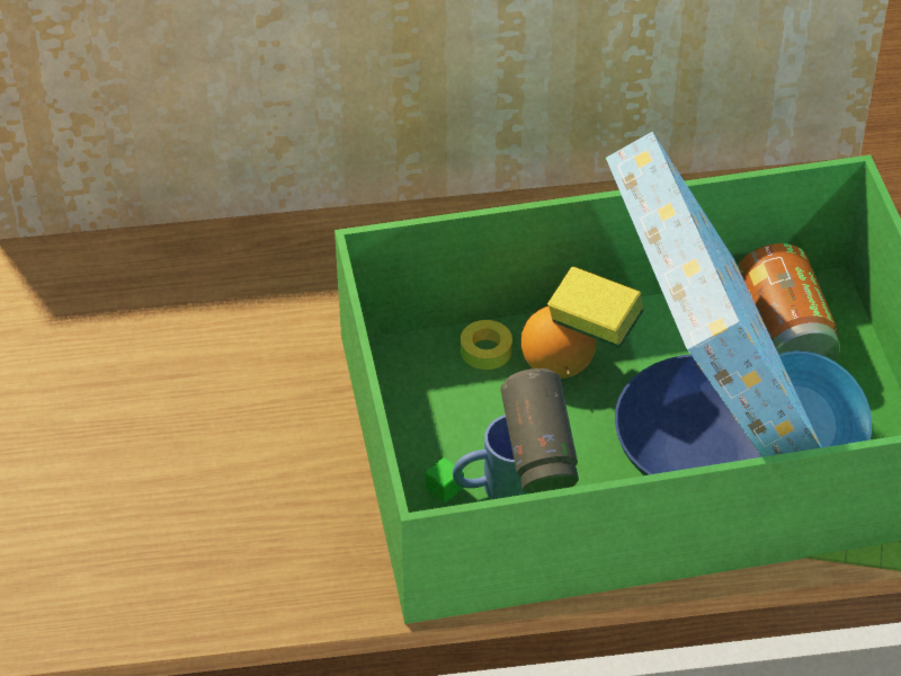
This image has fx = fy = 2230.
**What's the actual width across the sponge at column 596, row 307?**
About 0.06 metres

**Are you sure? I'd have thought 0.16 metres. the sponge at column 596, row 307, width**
About 0.06 metres

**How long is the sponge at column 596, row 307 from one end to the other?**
About 0.09 metres

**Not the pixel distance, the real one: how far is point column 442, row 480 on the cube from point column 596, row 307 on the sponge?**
About 0.25 metres

